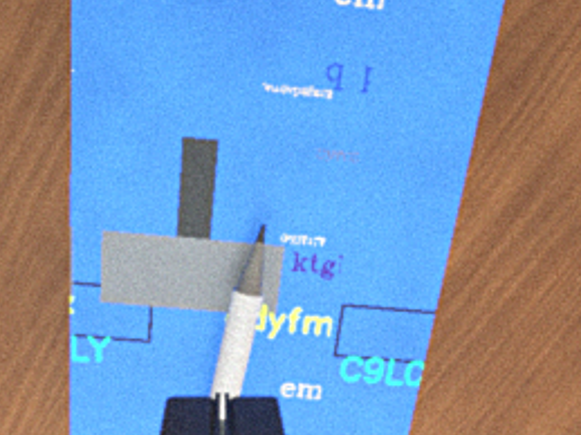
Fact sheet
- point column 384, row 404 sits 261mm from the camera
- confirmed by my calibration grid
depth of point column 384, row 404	261mm
